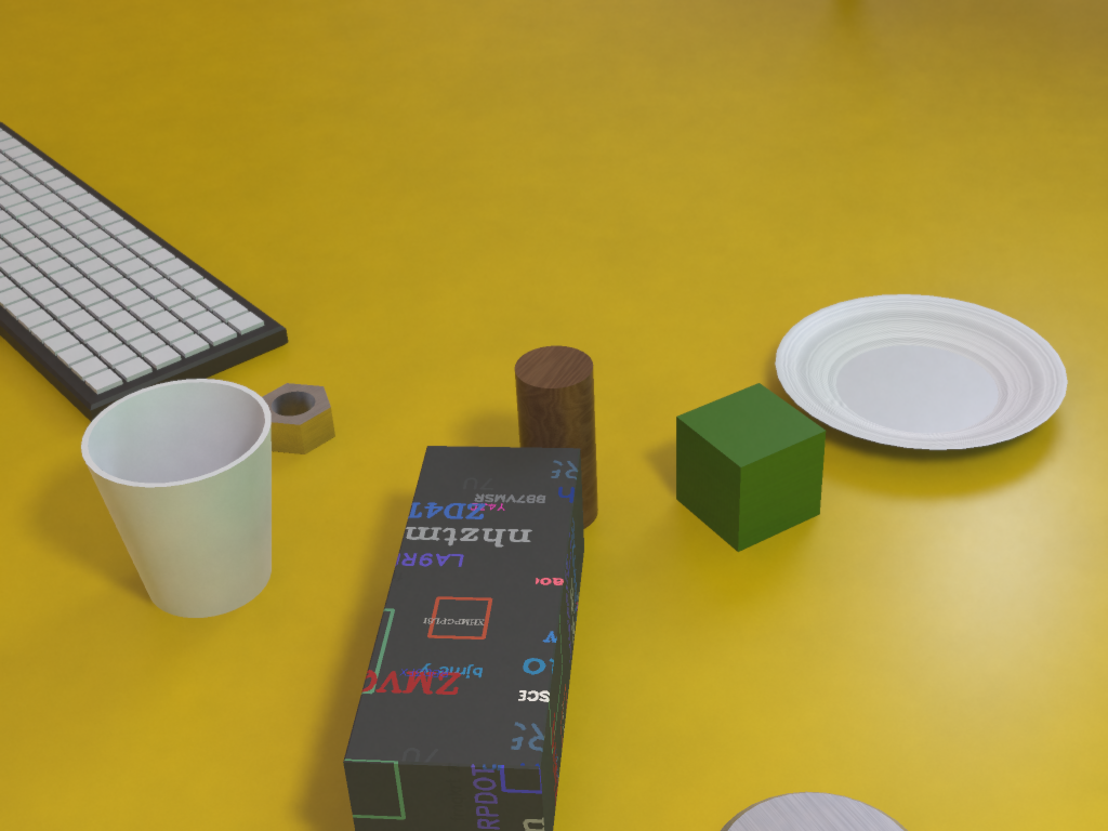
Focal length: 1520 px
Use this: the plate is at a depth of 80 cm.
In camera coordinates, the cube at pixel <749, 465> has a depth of 67 cm.
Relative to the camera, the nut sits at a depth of 76 cm.
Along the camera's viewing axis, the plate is 80 cm out.
